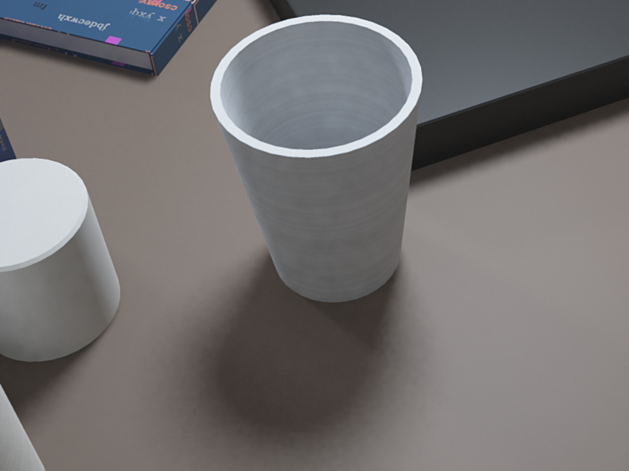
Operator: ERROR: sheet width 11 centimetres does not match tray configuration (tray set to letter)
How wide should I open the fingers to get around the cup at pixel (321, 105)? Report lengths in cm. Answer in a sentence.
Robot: I'd put it at 6 centimetres.
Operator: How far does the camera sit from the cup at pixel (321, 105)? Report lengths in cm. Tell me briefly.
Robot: Depth: 40.6 centimetres.
